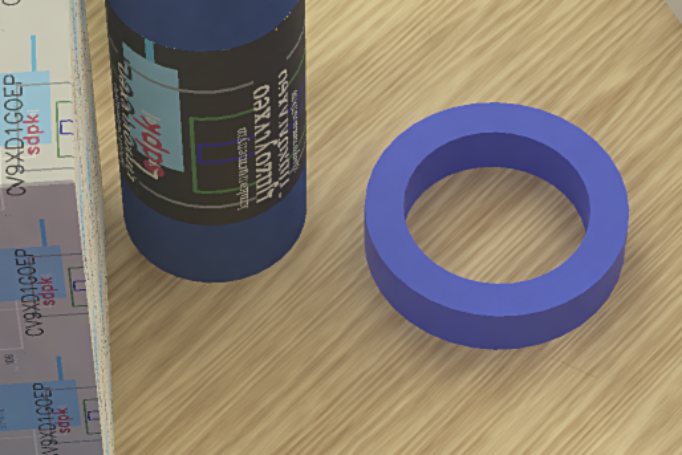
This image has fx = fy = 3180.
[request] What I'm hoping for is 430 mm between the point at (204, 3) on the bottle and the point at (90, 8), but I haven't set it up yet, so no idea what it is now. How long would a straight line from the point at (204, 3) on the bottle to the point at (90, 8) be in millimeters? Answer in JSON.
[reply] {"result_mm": 237}
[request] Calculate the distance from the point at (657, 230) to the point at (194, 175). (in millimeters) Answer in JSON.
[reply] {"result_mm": 203}
